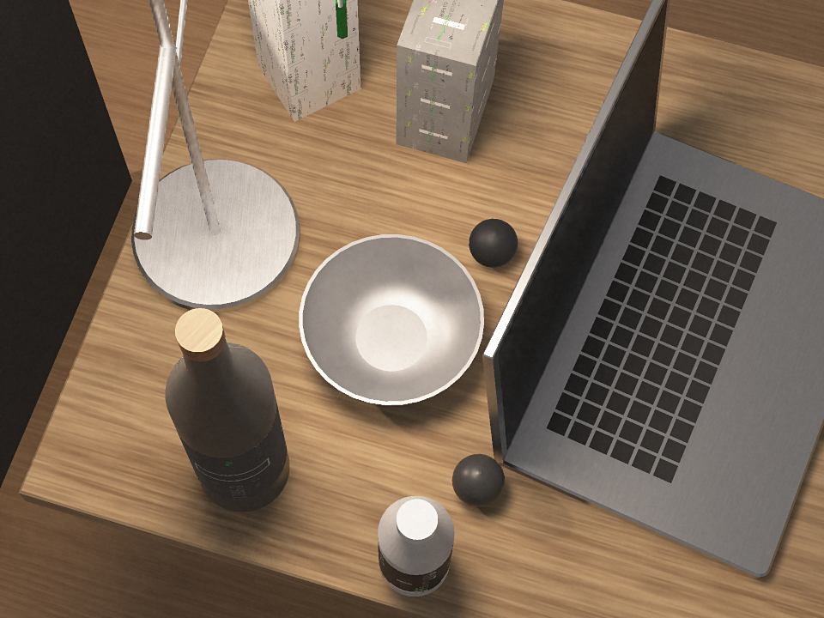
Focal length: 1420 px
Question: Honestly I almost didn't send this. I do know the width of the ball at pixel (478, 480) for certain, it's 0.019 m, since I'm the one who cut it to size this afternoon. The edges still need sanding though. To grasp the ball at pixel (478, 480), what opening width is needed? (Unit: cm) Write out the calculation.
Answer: Real size ≈ 1.9 cm, as given
There's nothing to calculate: the width is 1.9 cm.
